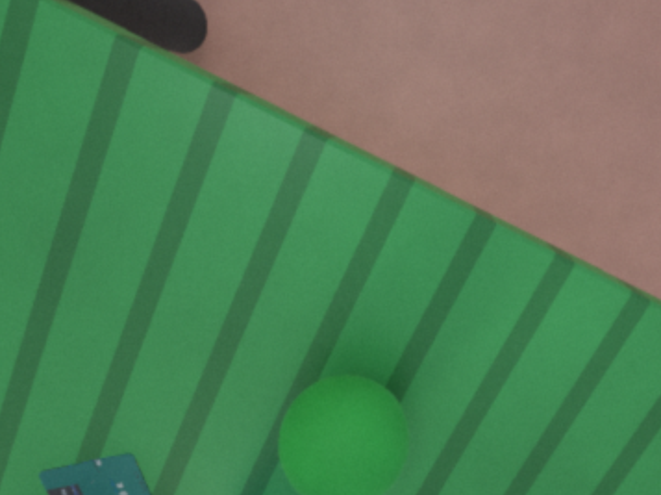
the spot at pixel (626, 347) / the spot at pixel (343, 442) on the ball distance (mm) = 147
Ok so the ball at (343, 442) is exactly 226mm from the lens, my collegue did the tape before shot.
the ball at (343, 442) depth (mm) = 226
